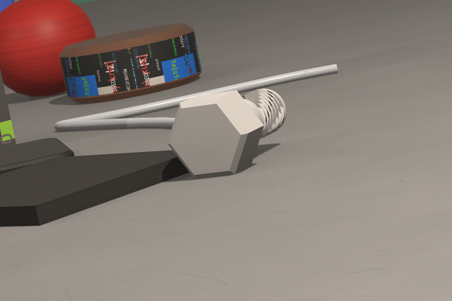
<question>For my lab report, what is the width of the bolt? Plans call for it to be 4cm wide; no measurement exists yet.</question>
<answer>3.3cm</answer>
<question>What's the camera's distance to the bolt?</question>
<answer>69.4cm</answer>
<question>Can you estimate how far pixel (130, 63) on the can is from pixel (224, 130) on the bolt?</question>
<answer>37.7cm</answer>
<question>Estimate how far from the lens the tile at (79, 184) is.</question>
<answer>69.7cm</answer>
